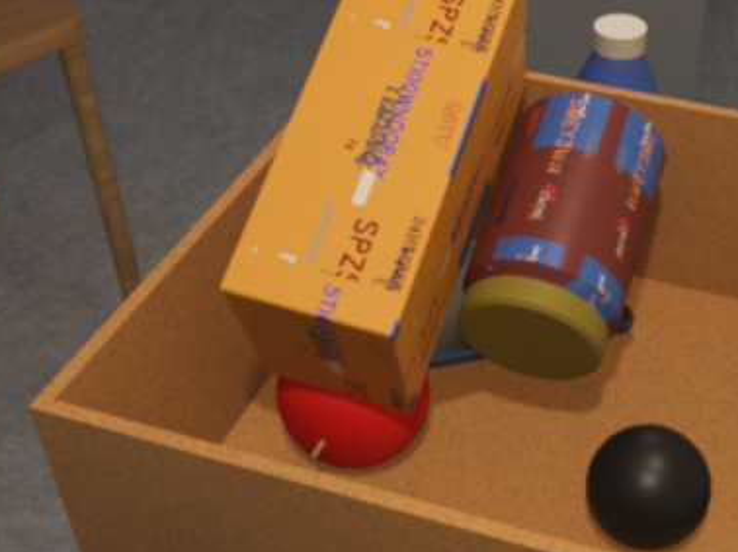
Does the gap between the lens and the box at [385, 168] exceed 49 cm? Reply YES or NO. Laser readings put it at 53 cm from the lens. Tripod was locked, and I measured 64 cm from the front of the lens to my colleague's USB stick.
YES

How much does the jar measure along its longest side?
It's 15 cm long.

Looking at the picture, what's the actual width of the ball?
6 cm wide.

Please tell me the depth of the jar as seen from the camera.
59 cm.

